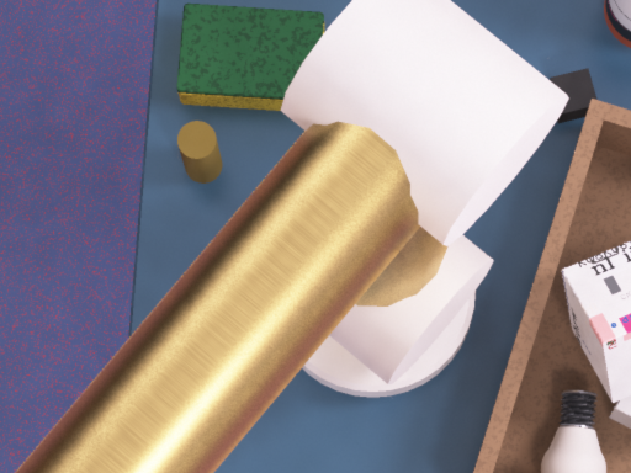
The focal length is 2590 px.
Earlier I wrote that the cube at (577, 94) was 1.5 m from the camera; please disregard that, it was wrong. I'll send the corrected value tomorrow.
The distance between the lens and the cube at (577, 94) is 1.8 m.
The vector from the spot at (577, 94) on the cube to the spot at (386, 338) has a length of 0.3 m.
